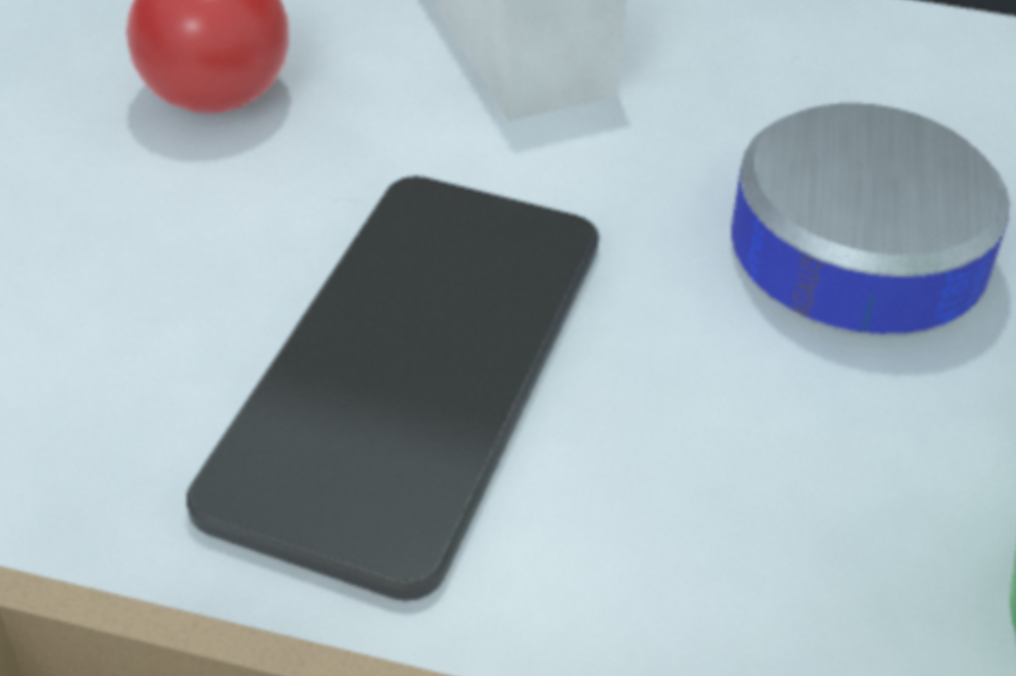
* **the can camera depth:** 45 centimeters.
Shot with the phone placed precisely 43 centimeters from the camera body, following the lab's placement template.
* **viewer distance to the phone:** 43 centimeters.
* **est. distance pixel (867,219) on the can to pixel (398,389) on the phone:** 15.4 centimeters.
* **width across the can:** 8.1 centimeters.
